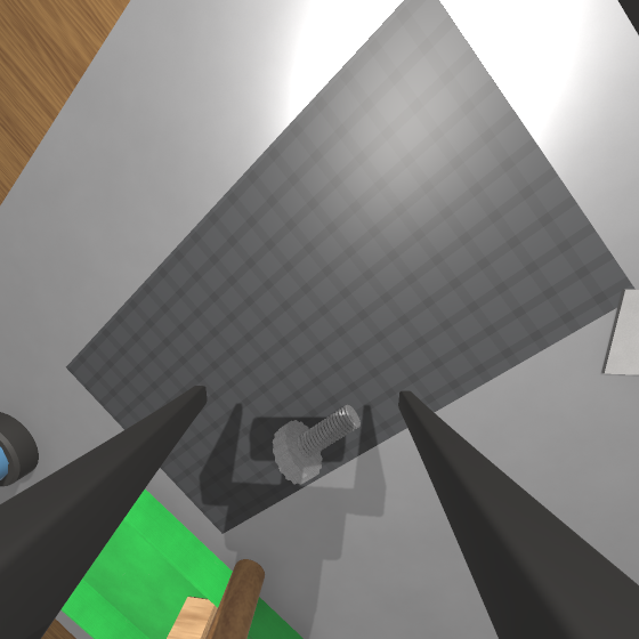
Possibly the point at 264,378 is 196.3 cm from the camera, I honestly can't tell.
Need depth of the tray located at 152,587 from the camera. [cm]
31.6 cm

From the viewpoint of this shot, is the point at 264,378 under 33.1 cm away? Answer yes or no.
yes

